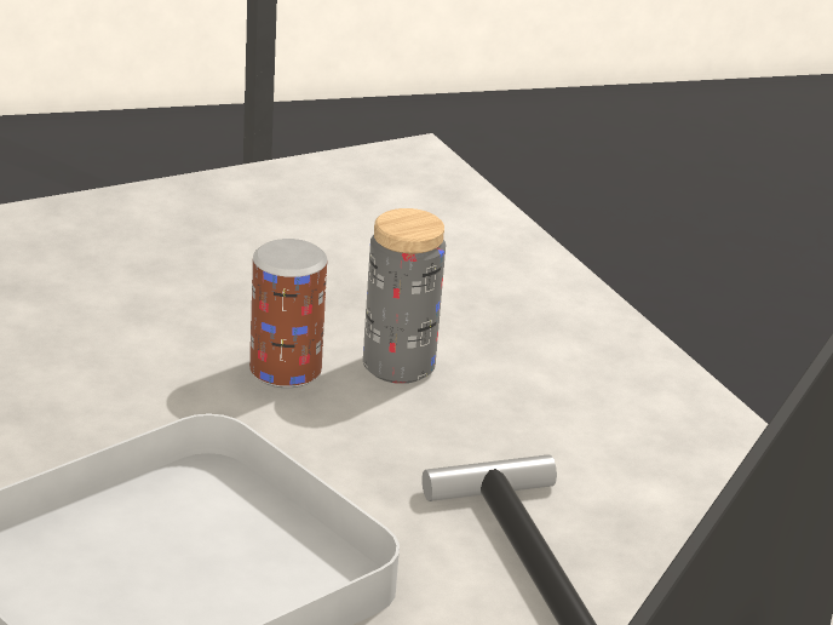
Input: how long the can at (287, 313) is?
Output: 0.13 m.
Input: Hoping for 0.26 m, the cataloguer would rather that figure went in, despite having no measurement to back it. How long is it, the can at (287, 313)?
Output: 0.13 m.
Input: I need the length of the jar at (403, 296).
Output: 0.16 m.
